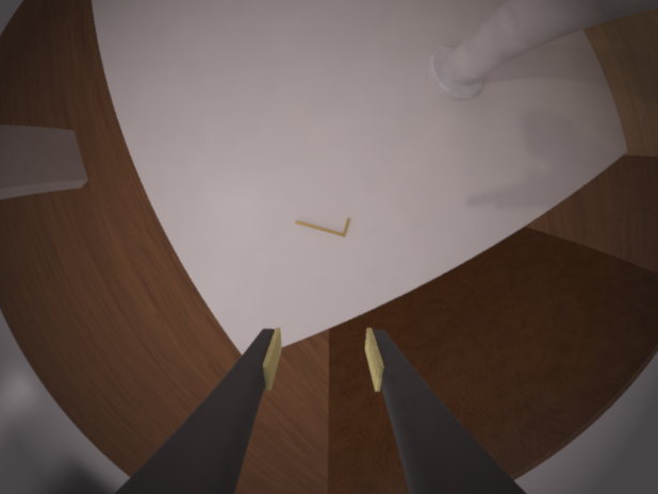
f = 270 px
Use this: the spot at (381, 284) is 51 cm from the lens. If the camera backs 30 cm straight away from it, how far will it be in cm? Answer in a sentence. It works out to 81 cm.
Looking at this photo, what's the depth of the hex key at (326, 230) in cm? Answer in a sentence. Relative to the camera, the hex key at (326, 230) sits at a depth of 47.9 cm.
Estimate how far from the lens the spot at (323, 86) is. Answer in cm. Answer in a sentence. The camera sees the spot at (323, 86) at a depth of 42.1 cm.
